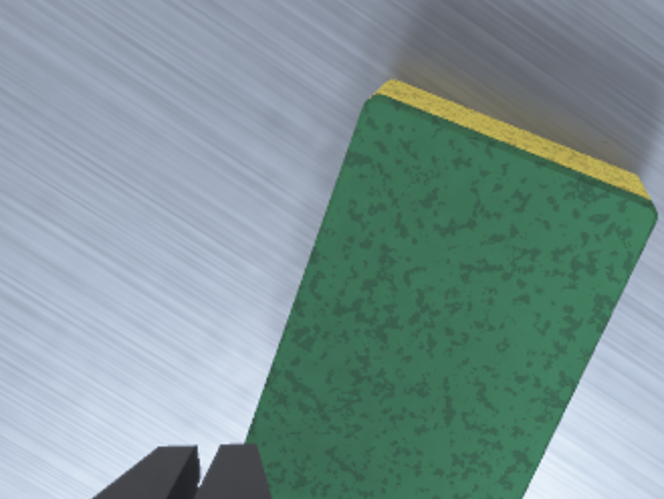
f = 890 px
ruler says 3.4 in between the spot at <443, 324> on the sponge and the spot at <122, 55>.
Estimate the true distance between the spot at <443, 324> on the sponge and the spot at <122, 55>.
3.4 in
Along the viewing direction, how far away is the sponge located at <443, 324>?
about 6.6 in
